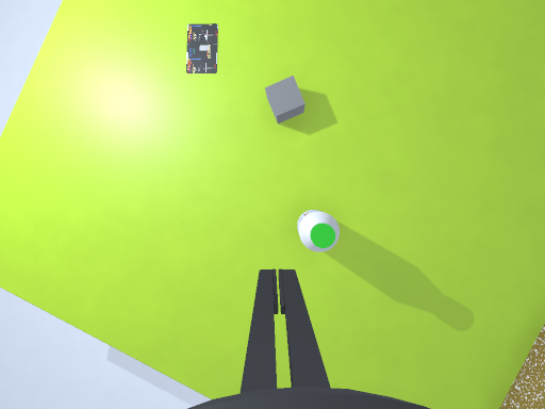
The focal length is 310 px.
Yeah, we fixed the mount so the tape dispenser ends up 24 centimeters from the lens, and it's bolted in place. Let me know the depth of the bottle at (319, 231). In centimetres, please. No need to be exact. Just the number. 37
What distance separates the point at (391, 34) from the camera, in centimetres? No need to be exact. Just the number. 52
